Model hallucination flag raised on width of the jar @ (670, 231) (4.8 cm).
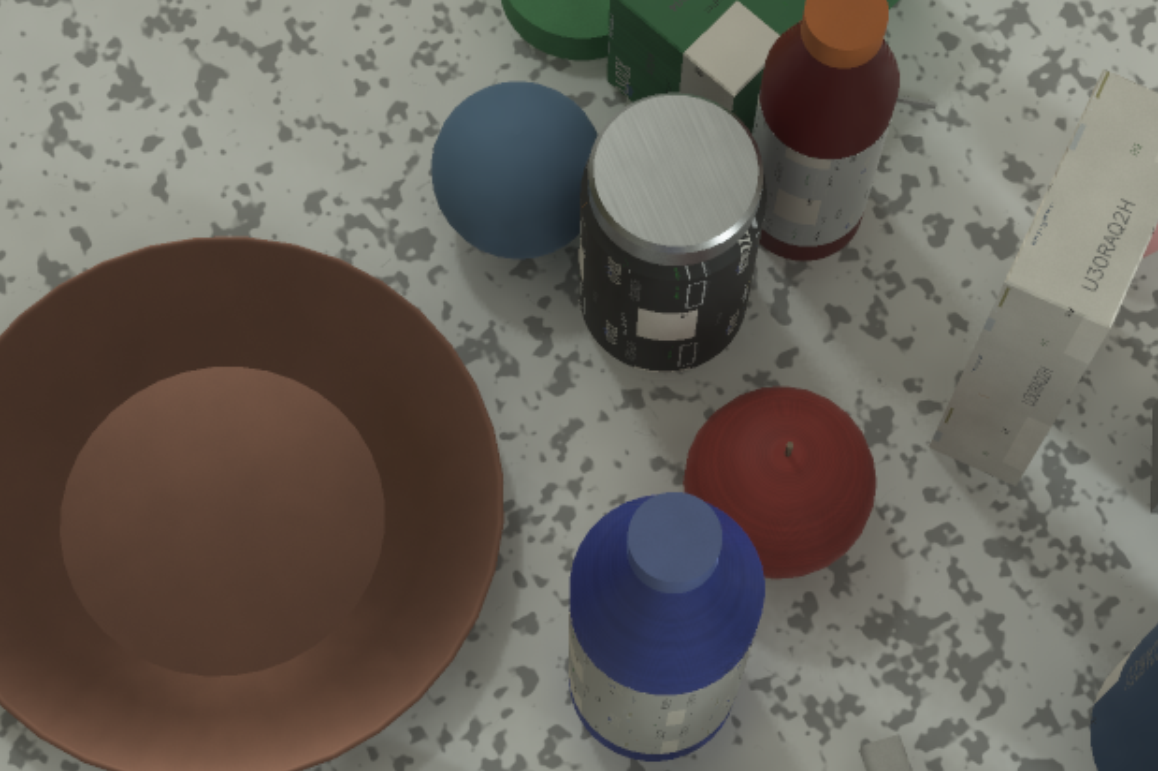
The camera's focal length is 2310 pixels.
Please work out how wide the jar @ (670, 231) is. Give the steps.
Distance: about 85.5 cm
Opposite edges: (580, 231), (759, 234)
Apparent size = sqrt((759 - 580)^2 + (234 - 231)^2) = 179 px
True size = distance * apparent size / focal length = 85.5 * 179 / 2310 = 6.6 cm
